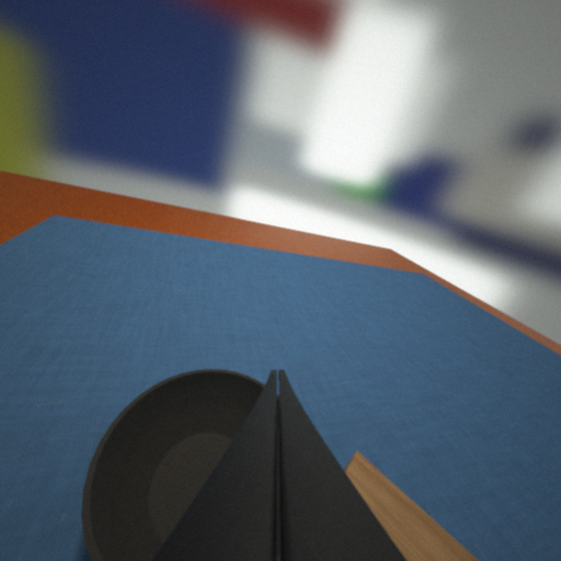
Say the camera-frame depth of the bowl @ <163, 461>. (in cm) ~17.1 centimeters
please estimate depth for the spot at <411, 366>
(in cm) ~35.8 centimeters
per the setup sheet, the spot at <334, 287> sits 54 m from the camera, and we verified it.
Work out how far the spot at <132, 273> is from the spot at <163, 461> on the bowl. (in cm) ~28.4 centimeters
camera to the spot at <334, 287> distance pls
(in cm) I think there's been a mix-up: it looks like 54.4 centimeters, not 54 m.
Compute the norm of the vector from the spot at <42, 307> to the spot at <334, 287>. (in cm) ~46.9 centimeters
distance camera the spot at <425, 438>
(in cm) ~25.2 centimeters
